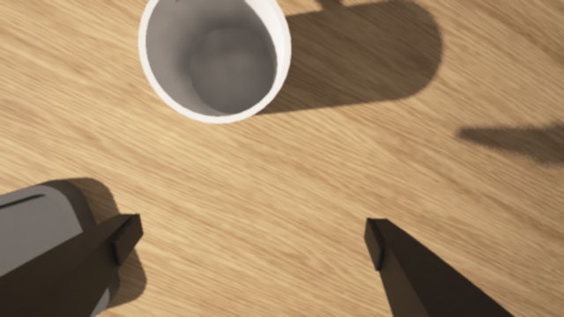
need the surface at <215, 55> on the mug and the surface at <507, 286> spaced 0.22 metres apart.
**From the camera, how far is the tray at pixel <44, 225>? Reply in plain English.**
The z-distance from the camera to the tray at pixel <44, 225> is 0.237 metres.

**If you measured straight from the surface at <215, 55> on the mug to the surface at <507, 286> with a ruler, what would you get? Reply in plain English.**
The surface at <215, 55> on the mug and the surface at <507, 286> are 0.329 metres apart.

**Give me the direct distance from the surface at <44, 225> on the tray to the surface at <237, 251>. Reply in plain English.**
A string stretched from the surface at <44, 225> on the tray to the surface at <237, 251> would measure 0.151 metres.

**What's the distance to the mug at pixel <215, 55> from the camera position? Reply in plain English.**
The camera is separated from the mug at pixel <215, 55> by 0.226 metres.

